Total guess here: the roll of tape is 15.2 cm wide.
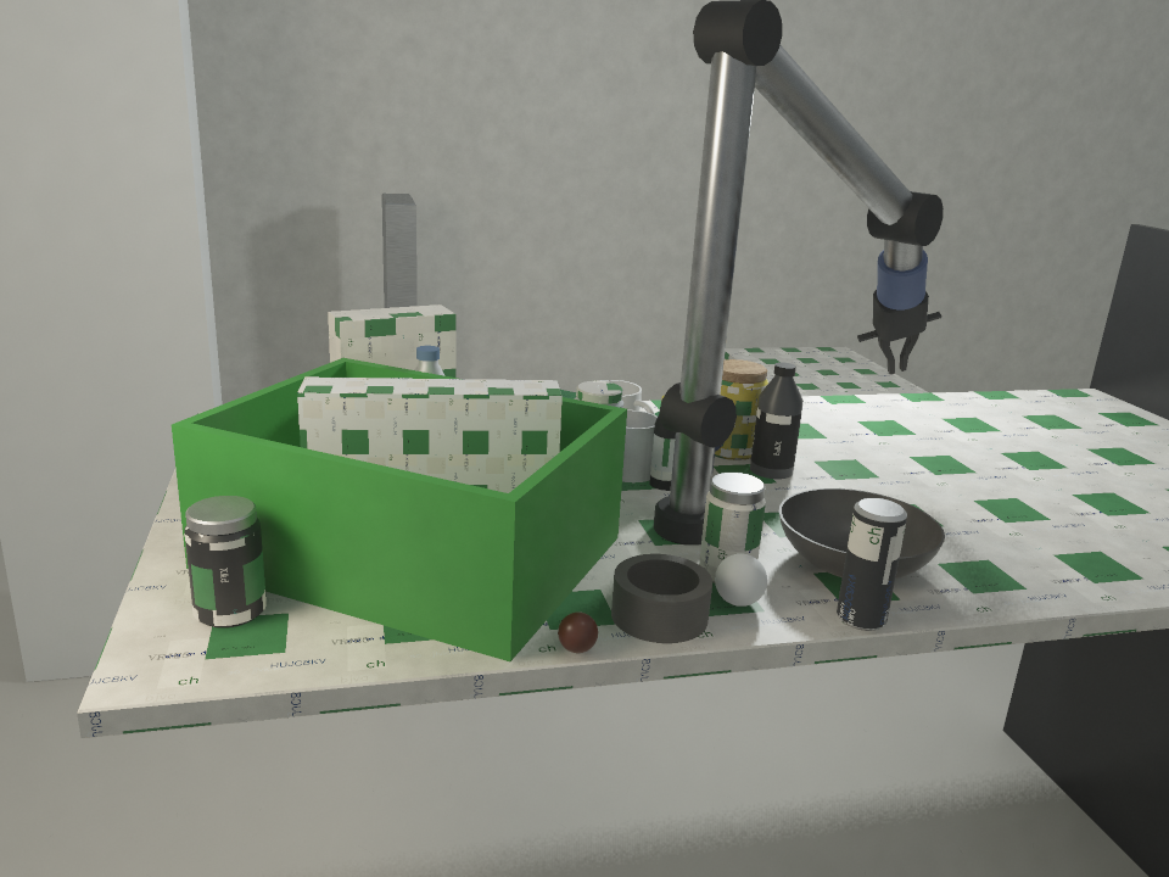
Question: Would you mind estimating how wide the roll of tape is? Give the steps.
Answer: Depth ≈ 96.7 cm
Edges: (612, 595), (709, 602)
Apparent size = √((709 − 612)² + (602 − 595)²) = 97 px
Focal length ≈ 950 px
True size = depth × apparent size / focal length = 96.7 × 97 / 950 = 9.9 cm
